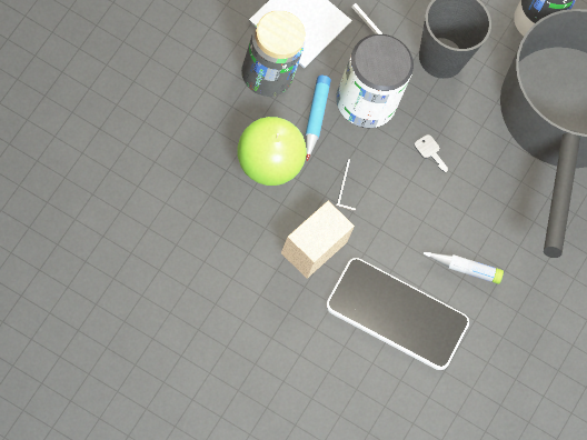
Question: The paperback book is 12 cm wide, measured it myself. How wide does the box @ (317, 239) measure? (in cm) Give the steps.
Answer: Distance ≈ 302.3 cm
Edges: (303, 223), (331, 255)
Size in the image = √((331 - 303)² + (255 - 223)²) = 43 px
Focal length ≈ 2640 px
Real size = distance · size in the image / focal length = 302.3 · 43 / 2640 = 4.9 cm
